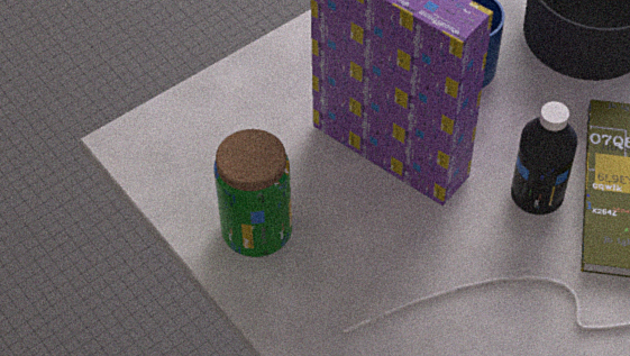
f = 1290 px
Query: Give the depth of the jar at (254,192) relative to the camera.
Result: The range from the camera to the jar at (254,192) is 1.36 m.
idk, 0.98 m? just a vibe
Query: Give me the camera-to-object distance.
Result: Seen from the camera, the jar at (254,192) lies at a depth of 1.36 m.
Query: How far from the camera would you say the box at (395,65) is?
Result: The camera is separated from the box at (395,65) by 1.37 m.
